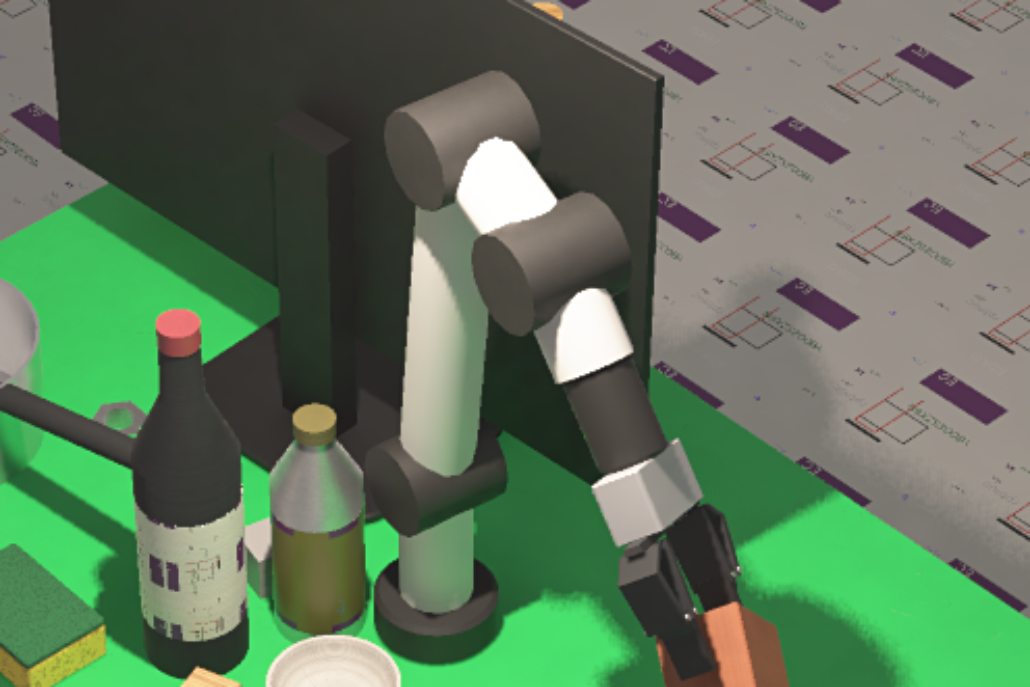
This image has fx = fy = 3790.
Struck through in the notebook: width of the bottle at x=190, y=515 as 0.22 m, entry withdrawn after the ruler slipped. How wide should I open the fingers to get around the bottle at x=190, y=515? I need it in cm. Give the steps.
Distance ≈ 260.6 cm
Edge pixels: (133, 498), (241, 490)
Size in the image = √((241 - 133)² + (498 - 490)²) = 108 px
Physical size = distance × size in the image / focal length = 260.6 × 108 / 3790 = 7.4 cm
